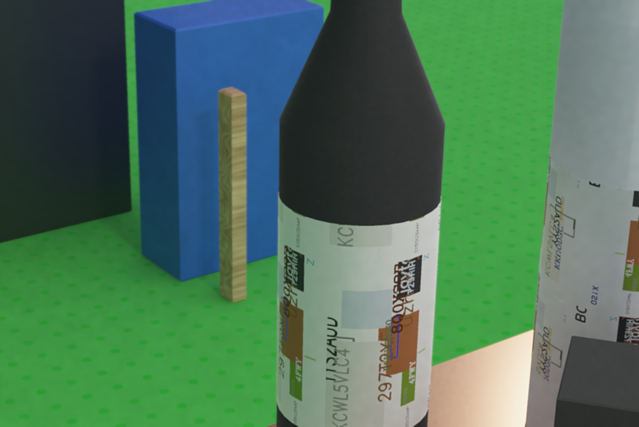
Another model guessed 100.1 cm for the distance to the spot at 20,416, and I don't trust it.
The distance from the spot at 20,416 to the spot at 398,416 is 158.1 cm.
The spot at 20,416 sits 213.4 cm from the camera.
